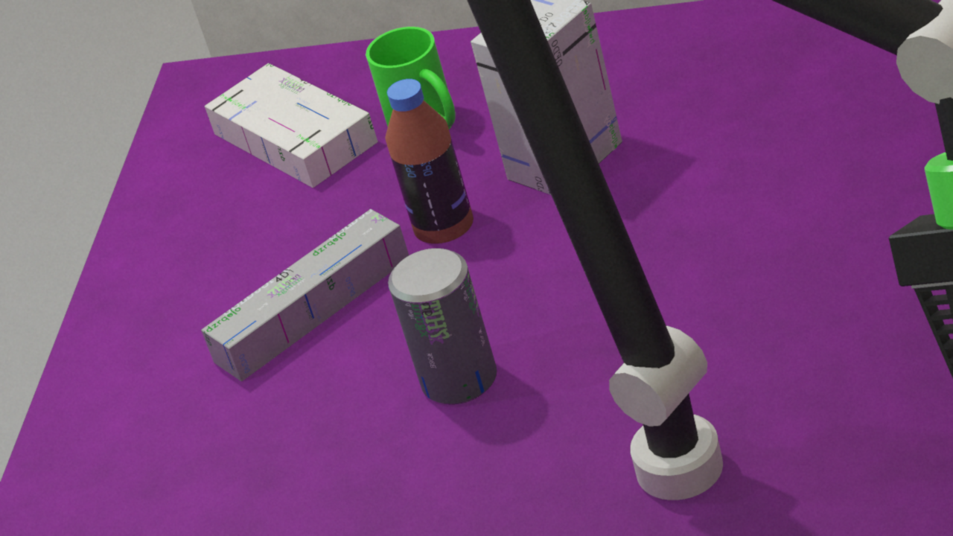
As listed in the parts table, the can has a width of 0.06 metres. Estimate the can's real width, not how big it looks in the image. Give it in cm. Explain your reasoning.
Real size: about 6.0 cm, as given
There's nothing to calculate: the width is 6.0 cm.
